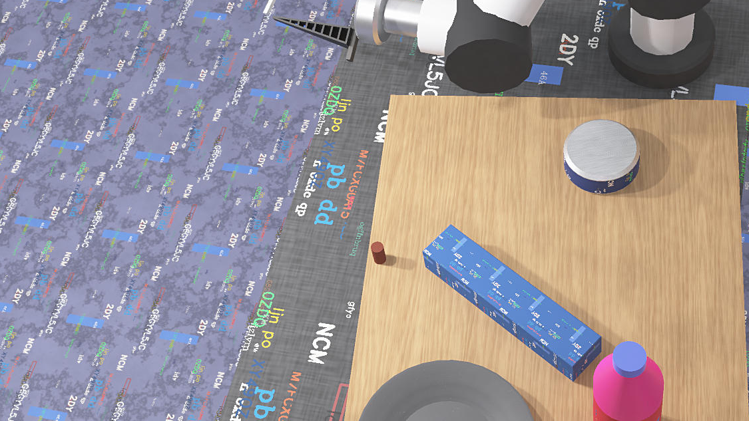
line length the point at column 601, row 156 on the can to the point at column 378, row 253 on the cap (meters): 0.27
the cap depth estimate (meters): 1.48
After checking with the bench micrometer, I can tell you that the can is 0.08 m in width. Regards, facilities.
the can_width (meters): 0.08
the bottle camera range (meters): 1.18
